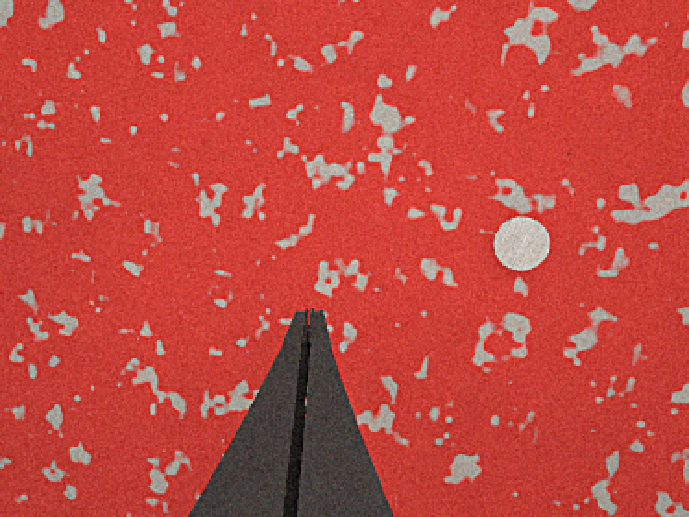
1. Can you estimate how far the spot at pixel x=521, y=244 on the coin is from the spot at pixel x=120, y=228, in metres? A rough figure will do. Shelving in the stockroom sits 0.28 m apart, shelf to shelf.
0.15 m
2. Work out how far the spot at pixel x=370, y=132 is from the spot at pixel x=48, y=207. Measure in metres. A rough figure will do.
0.13 m
